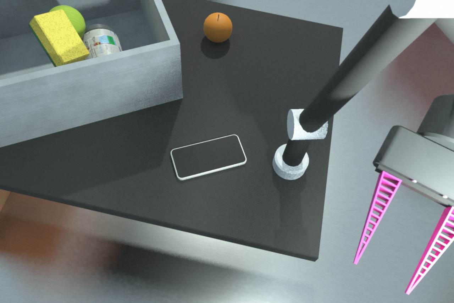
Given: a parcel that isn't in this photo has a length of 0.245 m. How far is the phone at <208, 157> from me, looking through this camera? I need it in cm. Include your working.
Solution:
Actual size ≈ 14.4 cm
Edges: (174, 165), (242, 148)
Apparent size = √((242 - 174)² + (165 - 148)²) = 70 px
Focal length ≈ 410 px
Depth = focal length · actual size / apparent size = 410 · 14.4 / 70 = 84.3 cm
